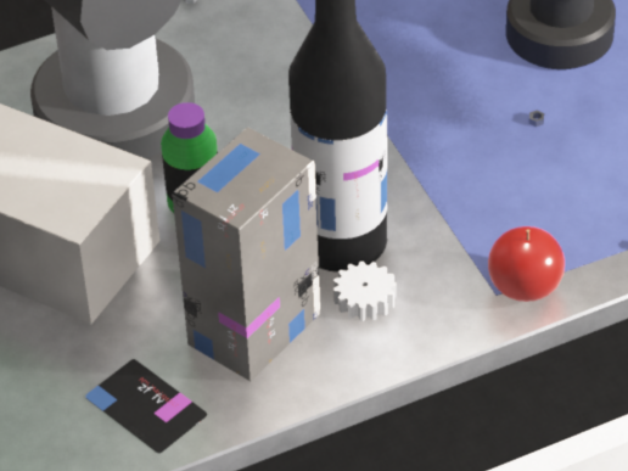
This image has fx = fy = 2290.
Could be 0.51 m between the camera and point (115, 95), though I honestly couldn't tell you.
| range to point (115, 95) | 1.96 m |
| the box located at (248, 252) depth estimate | 1.71 m |
